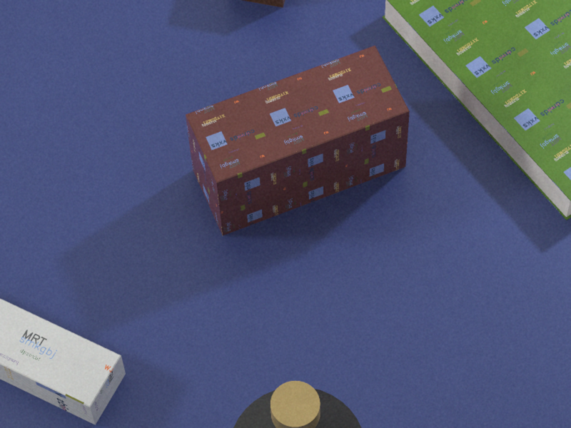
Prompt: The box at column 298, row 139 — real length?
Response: roughly 18cm

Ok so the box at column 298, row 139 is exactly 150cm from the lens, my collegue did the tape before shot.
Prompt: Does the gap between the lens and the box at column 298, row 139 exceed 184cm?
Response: no

